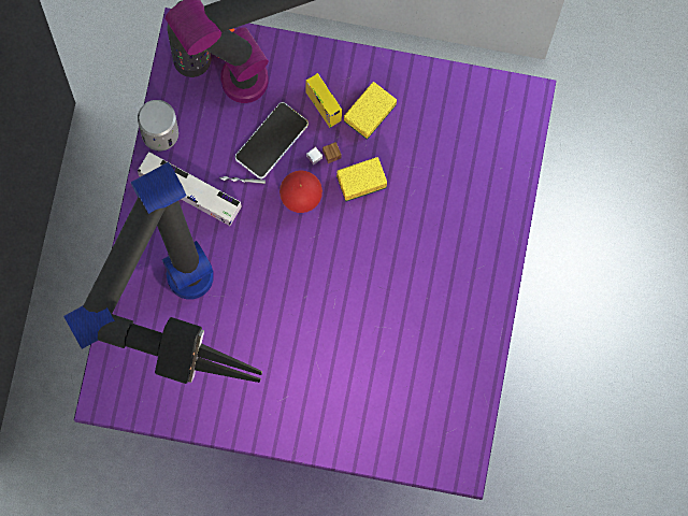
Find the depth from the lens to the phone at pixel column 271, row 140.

432 cm

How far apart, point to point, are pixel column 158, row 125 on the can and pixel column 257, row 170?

22 cm

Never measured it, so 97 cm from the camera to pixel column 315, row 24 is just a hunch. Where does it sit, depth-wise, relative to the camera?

527 cm

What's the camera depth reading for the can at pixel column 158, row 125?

422 cm

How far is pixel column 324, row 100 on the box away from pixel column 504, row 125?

37 cm

